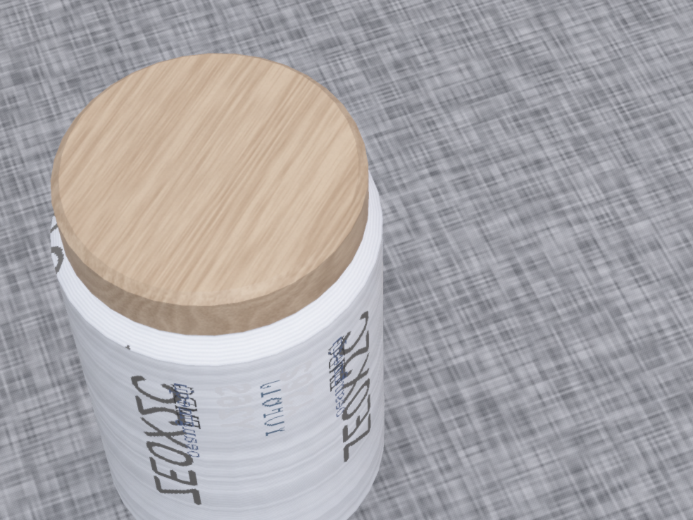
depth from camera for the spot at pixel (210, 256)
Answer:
360 mm
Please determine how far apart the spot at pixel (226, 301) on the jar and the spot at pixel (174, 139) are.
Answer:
42 mm
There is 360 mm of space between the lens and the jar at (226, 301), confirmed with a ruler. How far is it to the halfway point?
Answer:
180 mm
